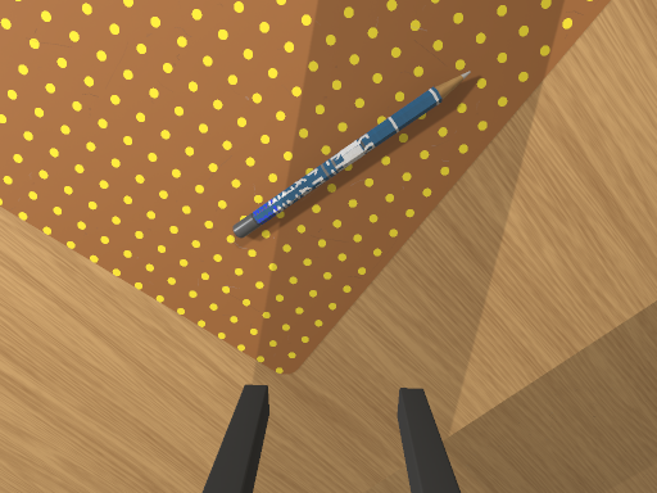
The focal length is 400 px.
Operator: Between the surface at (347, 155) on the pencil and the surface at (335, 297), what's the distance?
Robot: 0.083 m
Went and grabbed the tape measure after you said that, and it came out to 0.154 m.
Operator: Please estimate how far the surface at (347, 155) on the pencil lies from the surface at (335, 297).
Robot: 0.154 m
